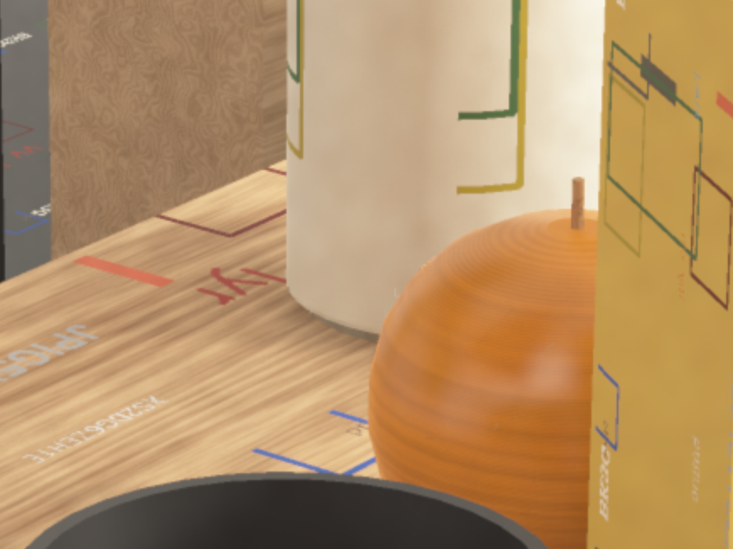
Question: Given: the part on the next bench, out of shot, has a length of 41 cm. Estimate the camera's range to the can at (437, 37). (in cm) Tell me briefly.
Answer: I'd say 106.1 cm.

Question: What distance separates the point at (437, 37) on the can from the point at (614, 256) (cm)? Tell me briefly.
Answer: Straight line: 19.3 cm.

